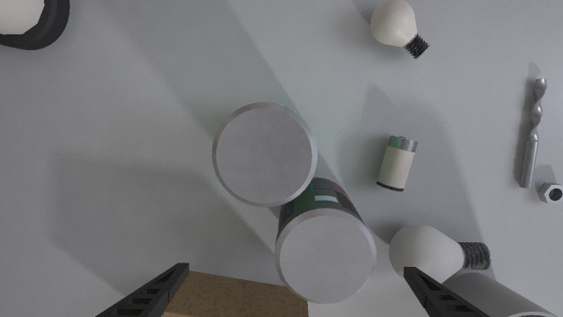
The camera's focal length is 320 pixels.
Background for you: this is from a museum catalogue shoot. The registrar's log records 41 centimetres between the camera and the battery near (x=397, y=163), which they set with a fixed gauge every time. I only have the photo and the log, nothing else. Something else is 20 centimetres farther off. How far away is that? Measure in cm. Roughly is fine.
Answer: 61 centimetres.
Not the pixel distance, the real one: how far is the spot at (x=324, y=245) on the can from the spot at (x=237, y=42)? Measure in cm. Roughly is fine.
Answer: 28 centimetres.
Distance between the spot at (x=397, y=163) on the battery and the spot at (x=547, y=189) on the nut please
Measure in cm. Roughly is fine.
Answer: 21 centimetres.
